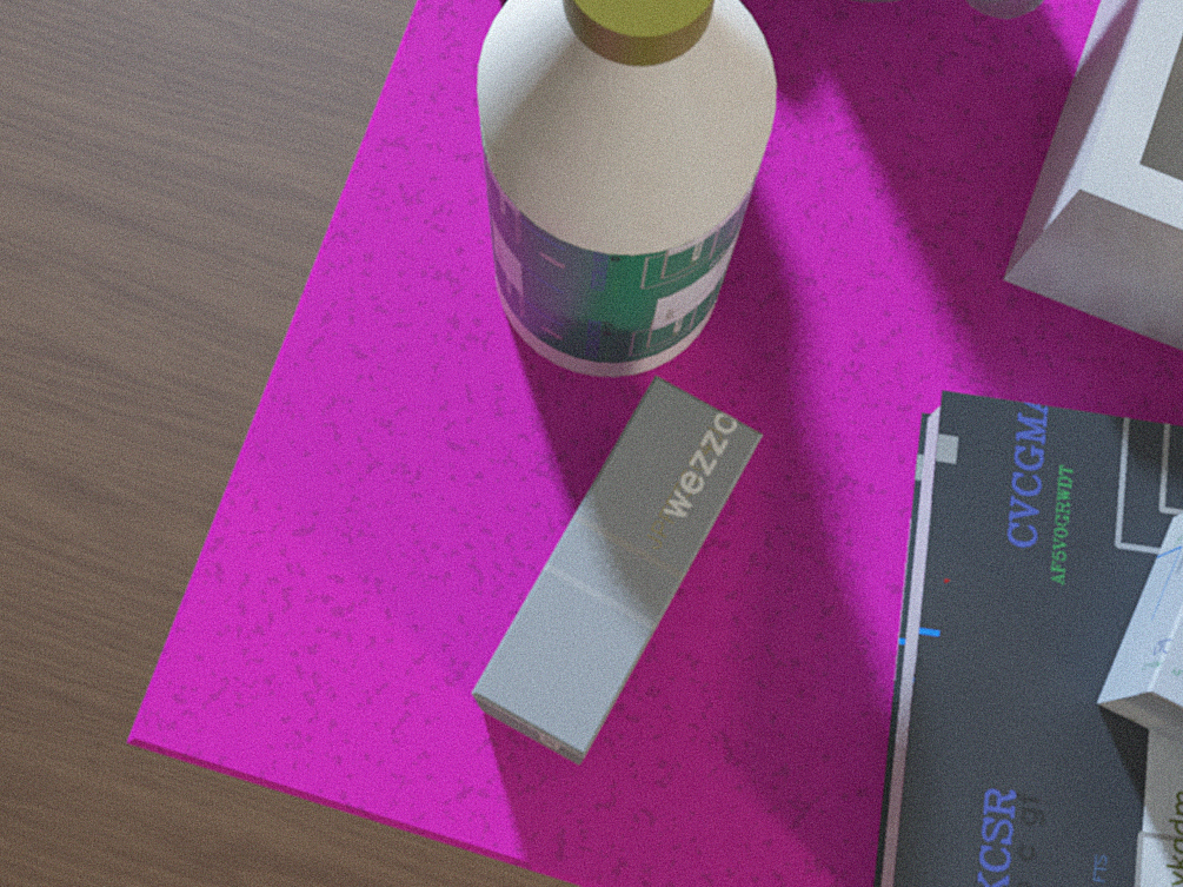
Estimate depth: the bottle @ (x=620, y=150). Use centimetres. 34.9
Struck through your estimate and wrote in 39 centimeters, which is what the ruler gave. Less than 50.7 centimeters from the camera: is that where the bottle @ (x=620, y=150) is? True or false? true
